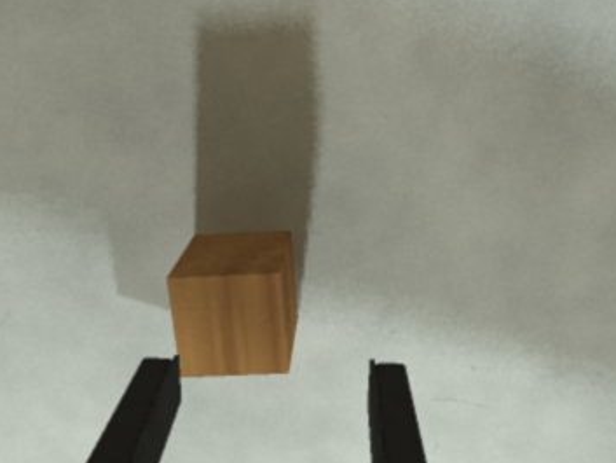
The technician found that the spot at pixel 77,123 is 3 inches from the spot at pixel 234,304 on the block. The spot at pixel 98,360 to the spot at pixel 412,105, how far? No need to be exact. 5 inches.
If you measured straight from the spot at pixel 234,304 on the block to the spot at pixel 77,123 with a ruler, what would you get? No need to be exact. 3 inches.
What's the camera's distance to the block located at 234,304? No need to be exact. 7 inches.
